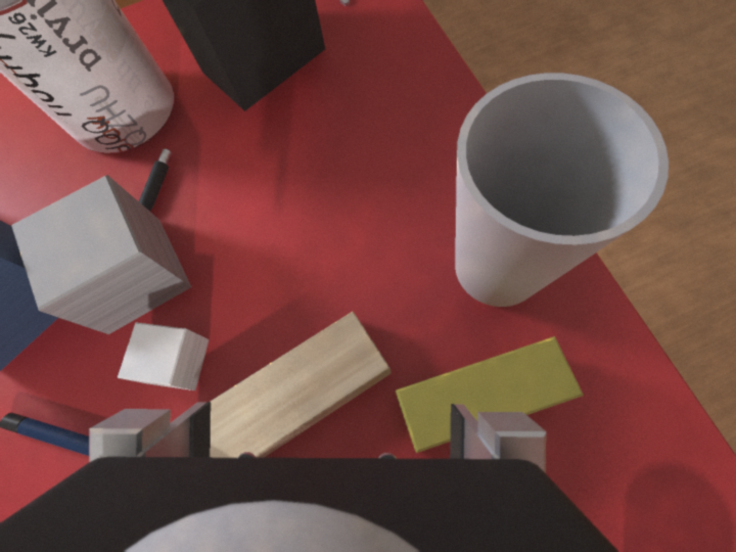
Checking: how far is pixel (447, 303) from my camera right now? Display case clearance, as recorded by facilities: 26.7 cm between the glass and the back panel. 24 cm.
